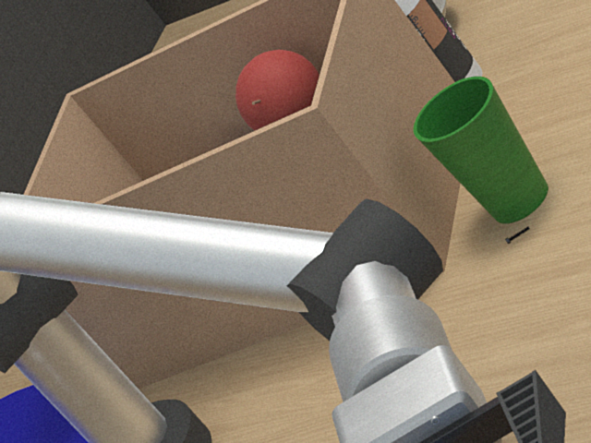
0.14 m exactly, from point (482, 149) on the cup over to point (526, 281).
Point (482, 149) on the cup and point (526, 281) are 0.14 m apart.
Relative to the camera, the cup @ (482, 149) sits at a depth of 2.03 m.
